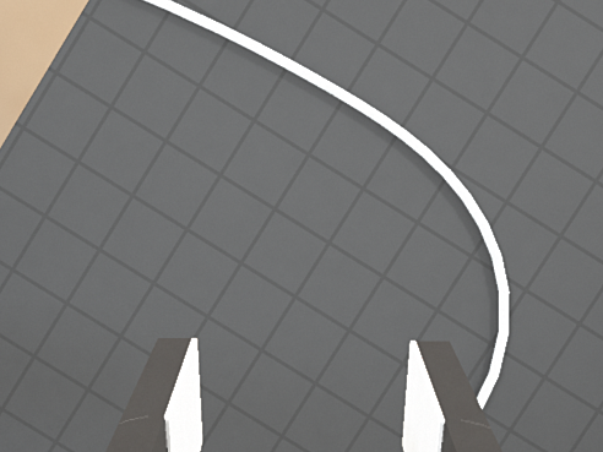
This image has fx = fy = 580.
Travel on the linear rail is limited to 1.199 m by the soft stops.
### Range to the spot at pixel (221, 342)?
0.366 m

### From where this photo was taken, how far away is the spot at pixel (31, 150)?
0.36 m

